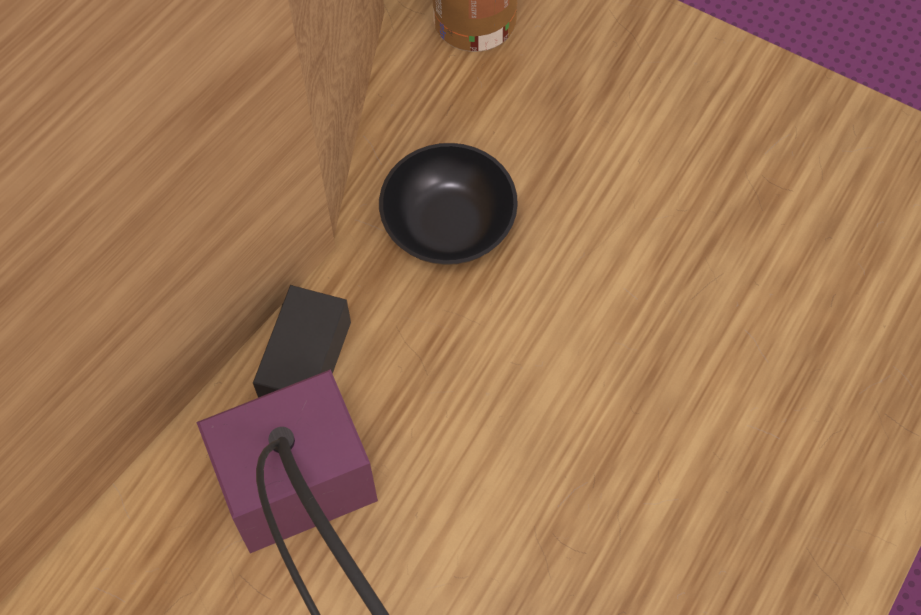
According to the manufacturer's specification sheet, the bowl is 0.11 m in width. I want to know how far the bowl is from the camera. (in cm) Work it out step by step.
Actual size = 11.0 cm, as given
Endpoints: (379, 203), (516, 203)
Size in pixels = 516 - 379 = 137 px
Focal length: about 1480 px
Depth = focal length * actual size / size in pixels = 1480 * 11.0 / 137 = 118.8 cm
